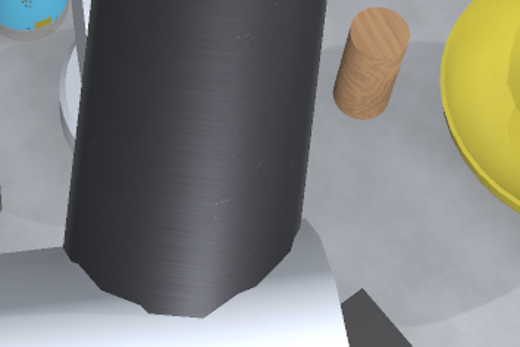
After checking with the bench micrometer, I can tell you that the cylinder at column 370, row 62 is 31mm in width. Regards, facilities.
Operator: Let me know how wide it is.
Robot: 31mm
